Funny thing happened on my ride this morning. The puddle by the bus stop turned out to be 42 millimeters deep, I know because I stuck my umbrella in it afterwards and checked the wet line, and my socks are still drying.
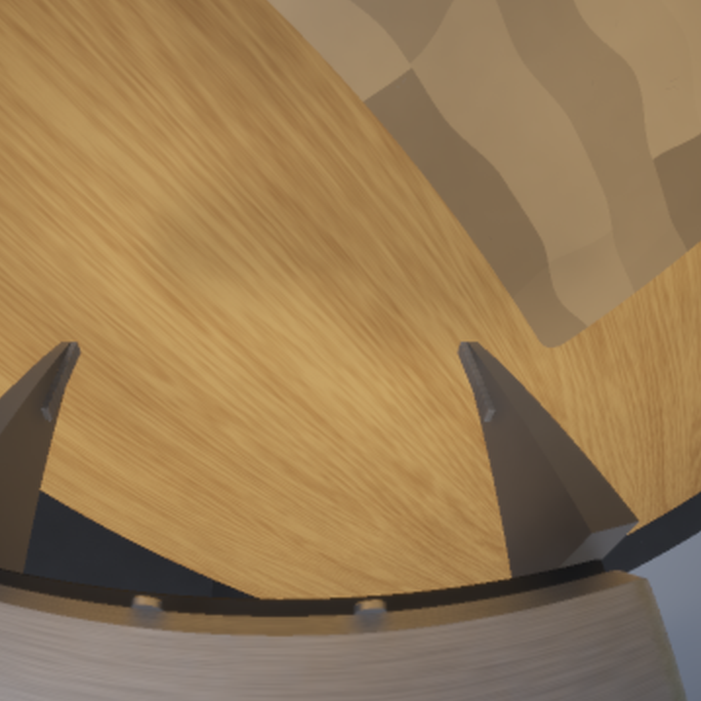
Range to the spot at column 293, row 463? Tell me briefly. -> The camera sees the spot at column 293, row 463 at a depth of 256 millimeters.
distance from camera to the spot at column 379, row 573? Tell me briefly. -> In camera coordinates, the spot at column 379, row 573 has a depth of 373 millimeters.
